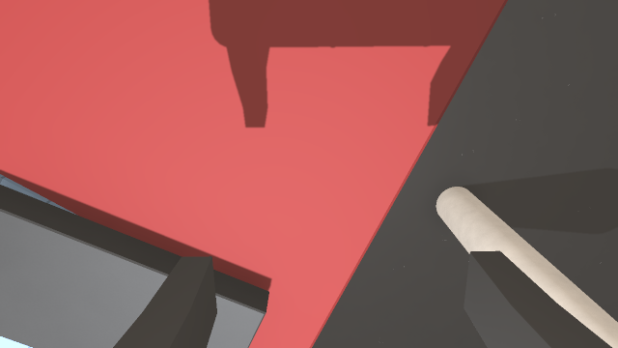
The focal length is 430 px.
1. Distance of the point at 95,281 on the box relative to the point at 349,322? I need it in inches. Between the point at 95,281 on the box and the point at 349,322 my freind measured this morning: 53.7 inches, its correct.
I get 53.7 inches.
